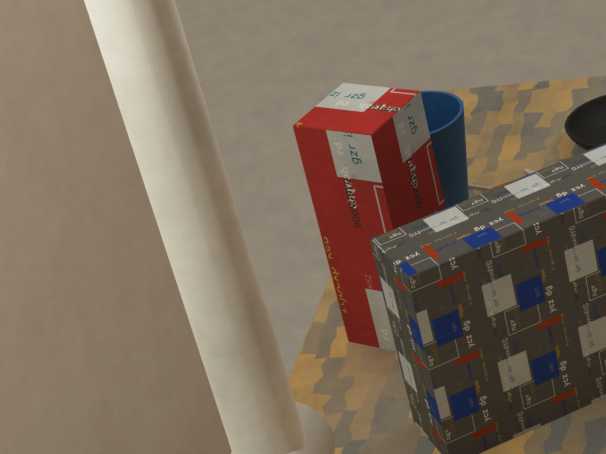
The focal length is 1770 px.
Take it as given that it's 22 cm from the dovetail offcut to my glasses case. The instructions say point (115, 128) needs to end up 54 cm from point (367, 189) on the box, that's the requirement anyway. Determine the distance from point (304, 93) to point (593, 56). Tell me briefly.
63.4 cm
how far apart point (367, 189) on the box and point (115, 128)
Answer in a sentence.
It comes to 53 cm.
